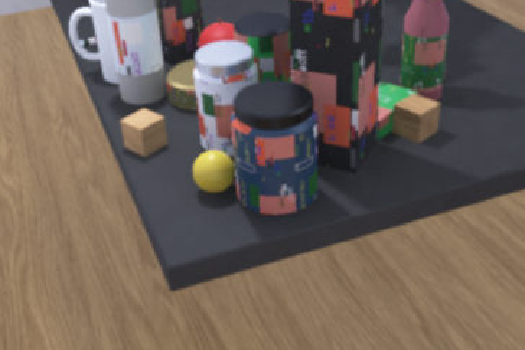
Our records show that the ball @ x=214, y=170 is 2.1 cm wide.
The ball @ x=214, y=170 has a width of 2.1 cm.
